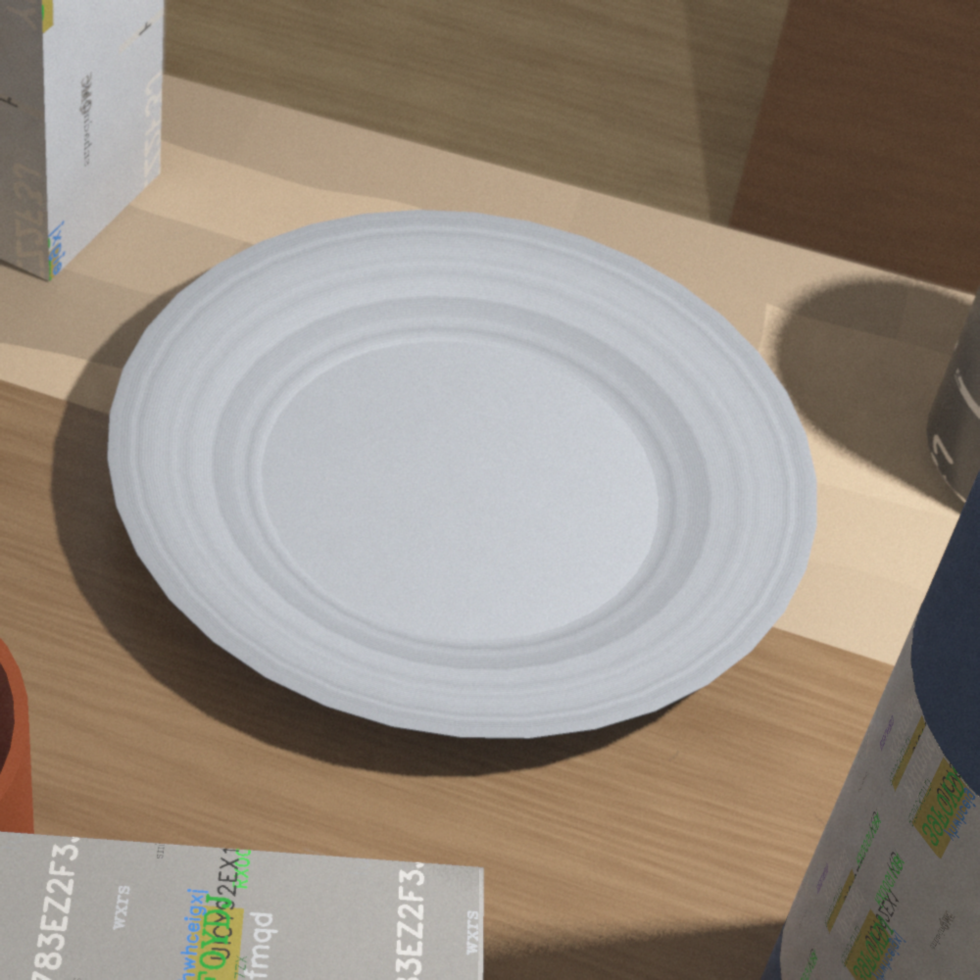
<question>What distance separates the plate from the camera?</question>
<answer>25.9 in.</answer>
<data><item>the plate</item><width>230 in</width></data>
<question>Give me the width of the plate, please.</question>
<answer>Roughly 8.1 in. The 230 in figure must have the wrong number or unit.</answer>
